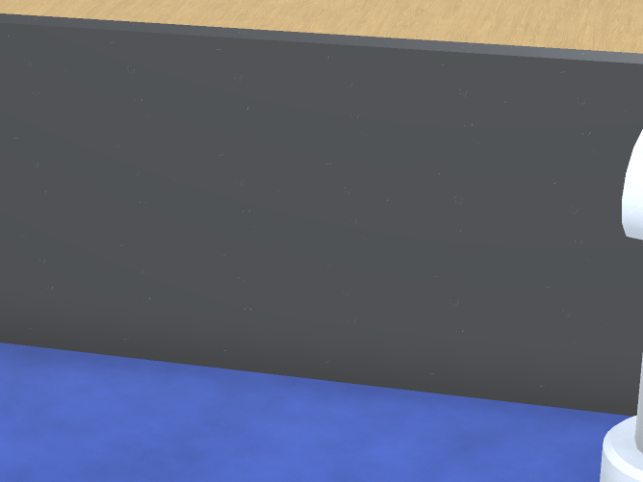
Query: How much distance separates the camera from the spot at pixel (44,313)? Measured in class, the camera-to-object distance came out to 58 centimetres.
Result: 58 centimetres.
